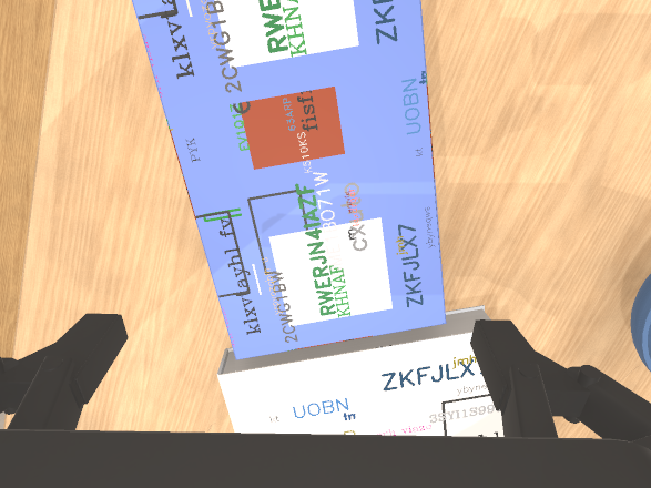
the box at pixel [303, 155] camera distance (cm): 21.1
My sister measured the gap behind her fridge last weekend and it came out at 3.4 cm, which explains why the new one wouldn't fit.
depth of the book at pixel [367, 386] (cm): 25.5
